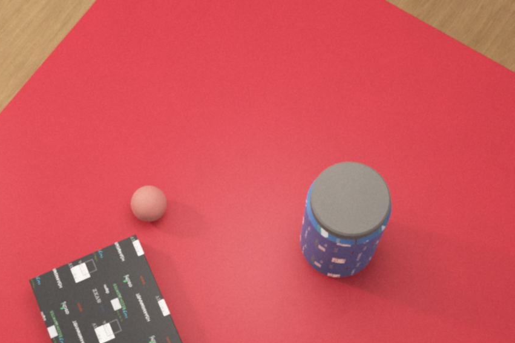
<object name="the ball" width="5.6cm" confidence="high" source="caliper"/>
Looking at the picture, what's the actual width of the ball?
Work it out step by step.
True size = 5.6 cm (from the question)
There's nothing to calculate: the width is 5.6 cm.
